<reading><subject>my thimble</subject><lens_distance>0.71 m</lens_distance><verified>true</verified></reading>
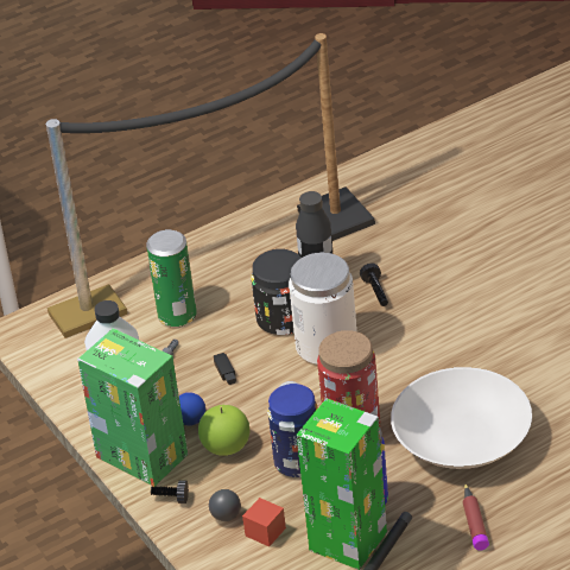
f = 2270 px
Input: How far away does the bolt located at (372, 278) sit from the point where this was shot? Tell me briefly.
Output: About 3.1 m from the camera.
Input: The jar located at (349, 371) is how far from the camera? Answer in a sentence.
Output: Its depth is about 2.8 m.
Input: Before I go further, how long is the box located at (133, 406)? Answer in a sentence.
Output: I make the box located at (133, 406) about 0.19 m.
